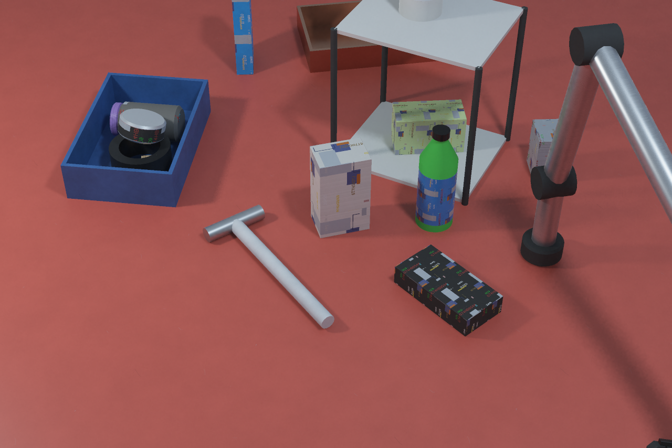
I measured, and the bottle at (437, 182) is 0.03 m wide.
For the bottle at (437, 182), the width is 0.03 m.
